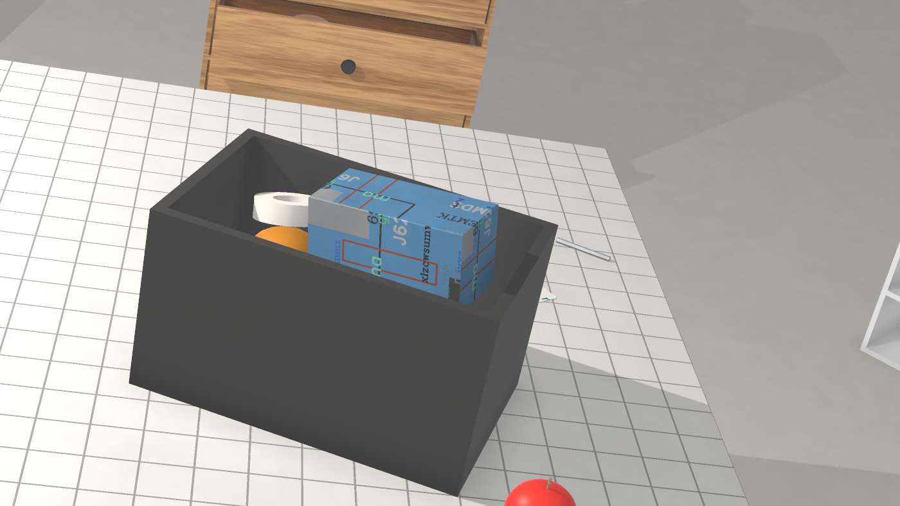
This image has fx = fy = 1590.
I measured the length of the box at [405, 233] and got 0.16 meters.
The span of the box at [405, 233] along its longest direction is 0.16 meters.
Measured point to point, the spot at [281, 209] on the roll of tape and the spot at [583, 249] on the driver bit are 0.48 meters apart.
